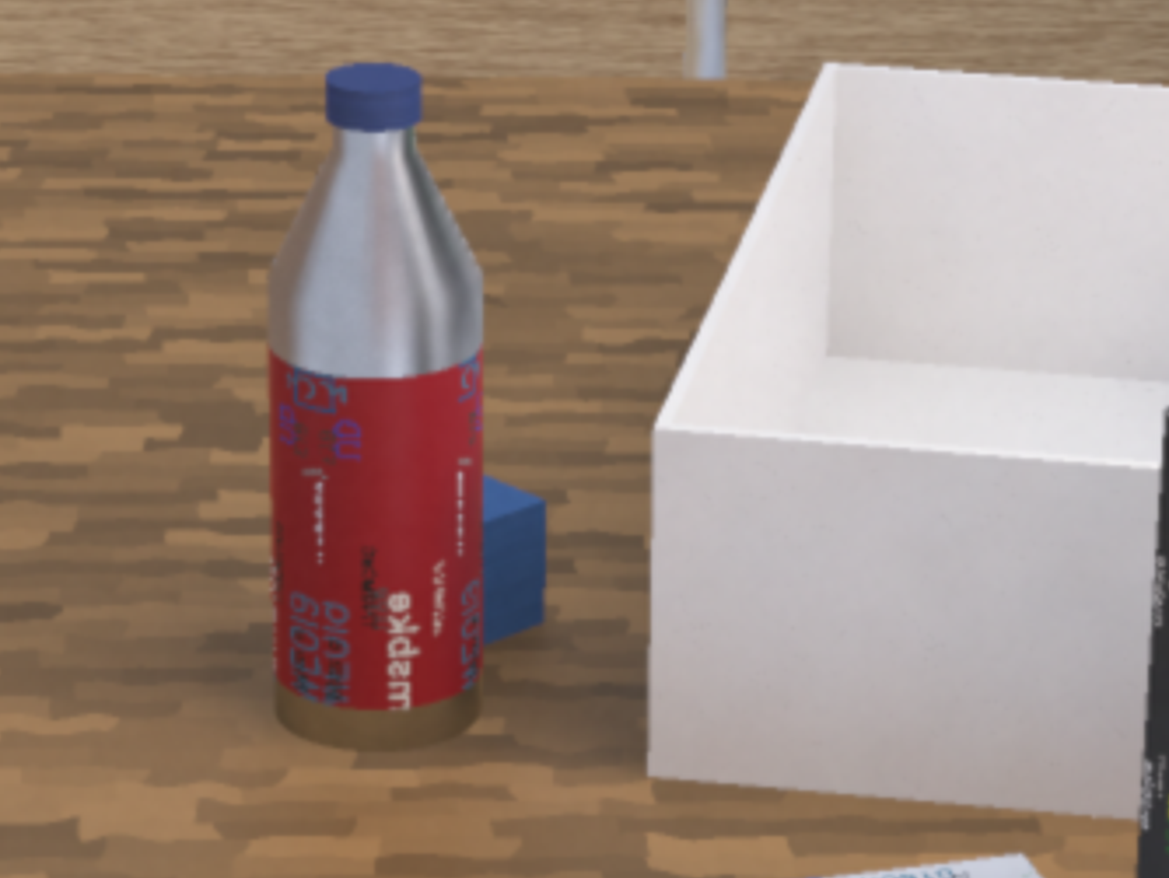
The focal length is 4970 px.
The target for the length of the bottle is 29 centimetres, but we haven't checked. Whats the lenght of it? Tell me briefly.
My estimate is 22 centimetres.
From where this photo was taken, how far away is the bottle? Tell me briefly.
156 centimetres.
